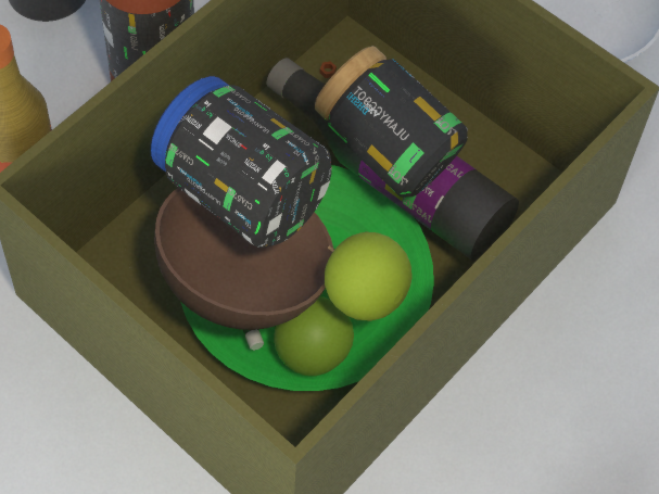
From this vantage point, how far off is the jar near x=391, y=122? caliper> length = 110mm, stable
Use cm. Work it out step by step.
Actual size ~ 11.0 cm (your figure)
Edge pixels: (337, 70), (442, 171)
Size in the image = sqrt((442 - 337)**2 + (171 - 70)**2) = 146 px
Focal length ~ 1520 px
Distance = focal length * actual size / size in the image = 1520 * 11.0 / 146 = 114.5 cm
